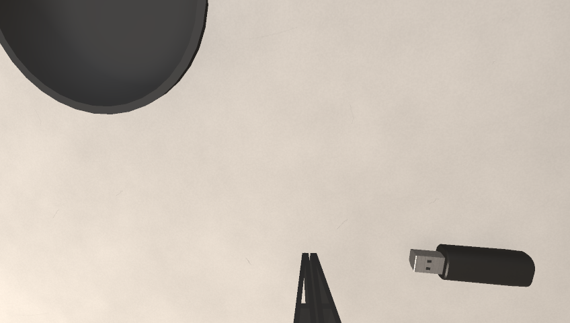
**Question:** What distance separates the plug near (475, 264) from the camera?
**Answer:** 11.2 cm.

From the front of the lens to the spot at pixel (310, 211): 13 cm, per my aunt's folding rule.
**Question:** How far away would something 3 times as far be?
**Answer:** 39 cm.

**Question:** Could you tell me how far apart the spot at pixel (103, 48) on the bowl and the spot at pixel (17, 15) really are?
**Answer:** 3 cm.

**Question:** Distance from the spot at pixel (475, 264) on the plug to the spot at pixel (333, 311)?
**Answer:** 6.4 cm.

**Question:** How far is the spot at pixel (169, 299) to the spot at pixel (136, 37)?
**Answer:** 13.5 cm.

